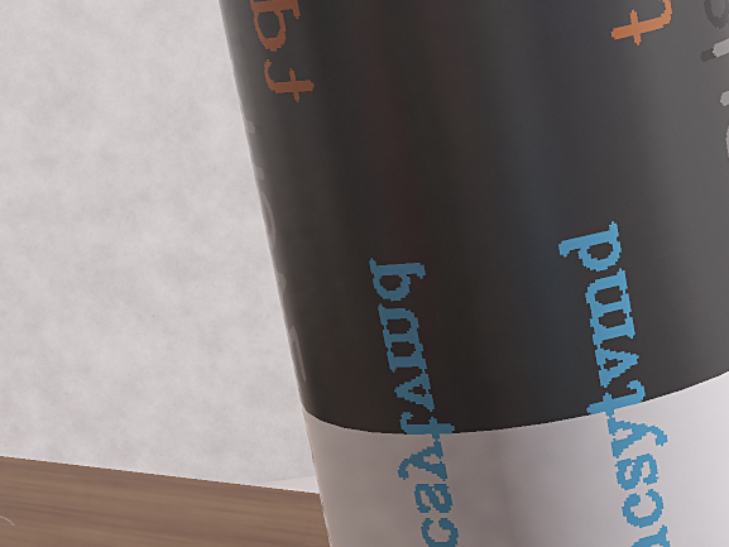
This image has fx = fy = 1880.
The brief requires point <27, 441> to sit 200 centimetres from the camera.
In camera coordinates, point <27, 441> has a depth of 349 centimetres.
